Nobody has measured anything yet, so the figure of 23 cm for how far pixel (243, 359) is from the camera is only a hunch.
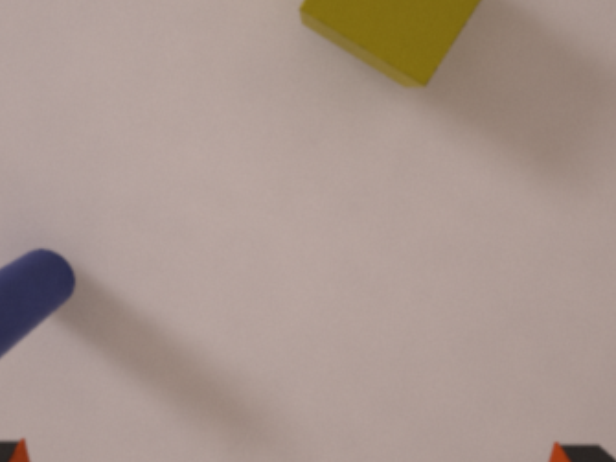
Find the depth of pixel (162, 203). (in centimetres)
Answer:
27.5 cm
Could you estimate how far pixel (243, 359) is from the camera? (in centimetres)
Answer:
29.5 cm
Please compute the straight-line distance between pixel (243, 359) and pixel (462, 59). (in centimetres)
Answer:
17.8 cm
